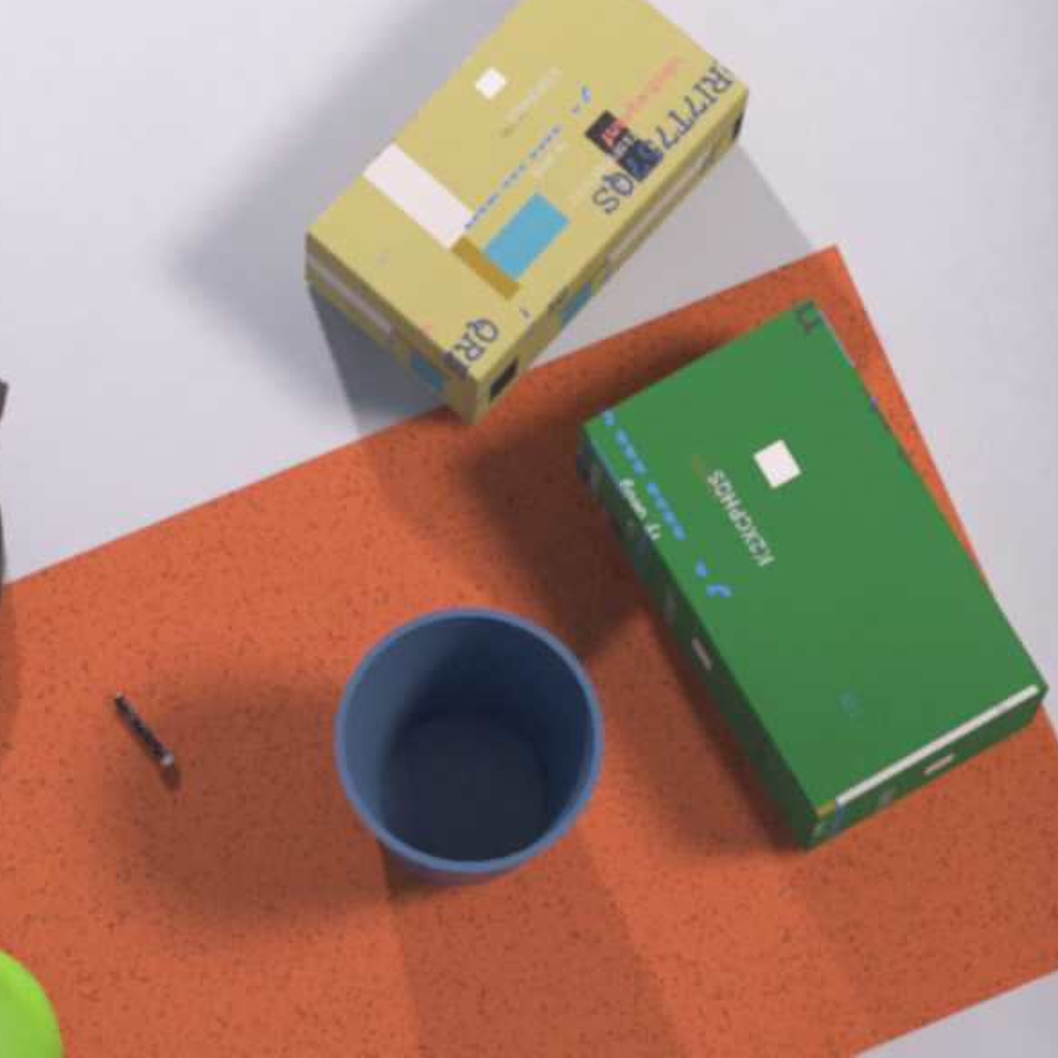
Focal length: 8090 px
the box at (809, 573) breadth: 0.3 ft
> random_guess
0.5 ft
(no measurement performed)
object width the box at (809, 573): 0.3 ft
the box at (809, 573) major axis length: 0.5 ft
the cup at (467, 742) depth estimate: 8.9 ft
